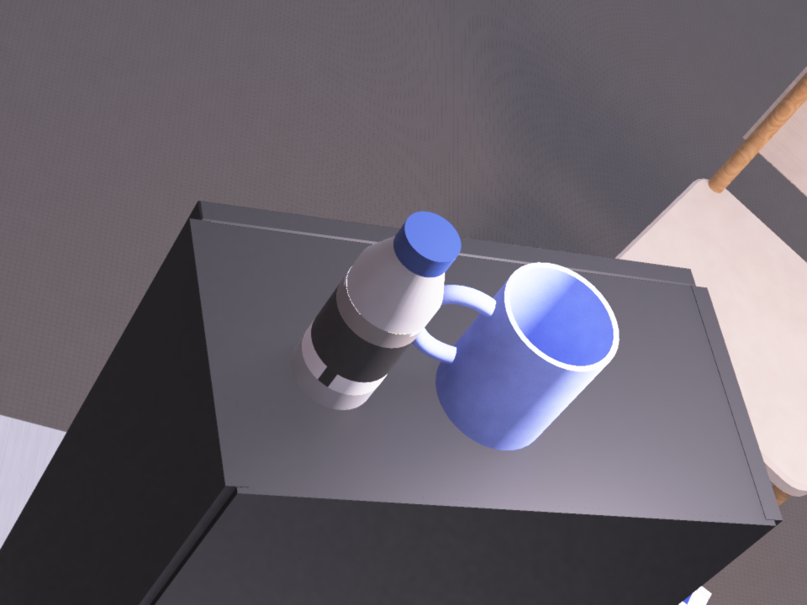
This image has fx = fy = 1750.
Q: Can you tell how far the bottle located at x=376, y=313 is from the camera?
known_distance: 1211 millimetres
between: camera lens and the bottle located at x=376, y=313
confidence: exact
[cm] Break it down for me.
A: Distance: about 121.1 cm (as stated)
No estimate is needed, so the answer is 121.1 cm.
